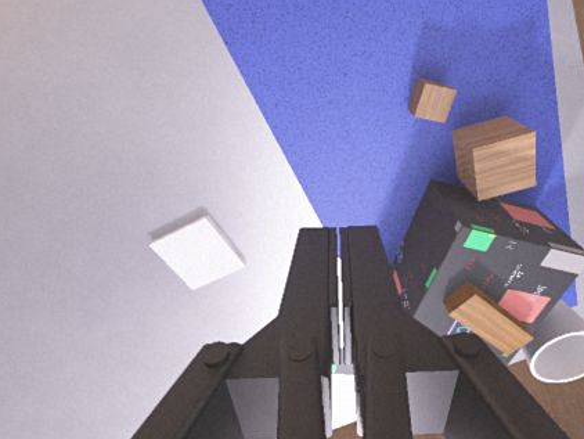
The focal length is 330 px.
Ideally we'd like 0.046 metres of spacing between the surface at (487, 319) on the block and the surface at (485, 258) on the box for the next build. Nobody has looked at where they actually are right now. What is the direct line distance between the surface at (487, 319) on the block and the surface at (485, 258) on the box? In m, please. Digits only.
0.053

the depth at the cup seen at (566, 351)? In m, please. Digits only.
0.318

